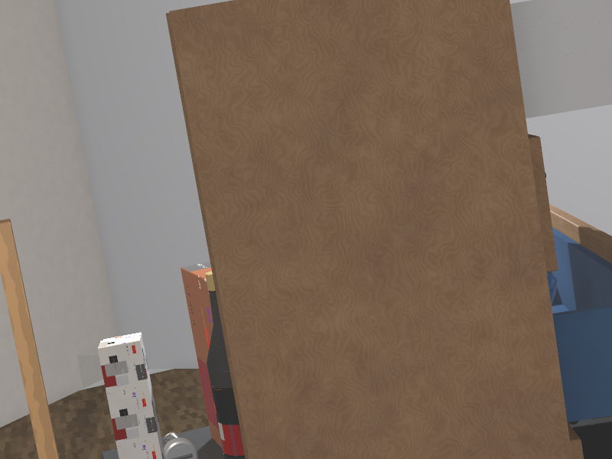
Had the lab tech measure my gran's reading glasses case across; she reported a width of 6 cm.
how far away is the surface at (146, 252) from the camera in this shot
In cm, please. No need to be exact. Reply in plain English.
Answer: The depth of the surface at (146, 252) is 557 cm.
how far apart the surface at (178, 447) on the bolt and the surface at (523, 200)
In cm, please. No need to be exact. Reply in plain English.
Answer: Taking depth into account, the surface at (178, 447) on the bolt and the surface at (523, 200) are 59 cm apart.
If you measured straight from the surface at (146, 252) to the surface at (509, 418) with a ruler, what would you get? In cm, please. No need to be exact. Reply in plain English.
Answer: The straight-line distance between the surface at (146, 252) and the surface at (509, 418) is 492 cm.
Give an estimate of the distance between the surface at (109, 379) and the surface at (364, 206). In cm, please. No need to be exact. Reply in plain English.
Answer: Going straight from the surface at (109, 379) to the surface at (364, 206) covers 44 cm.
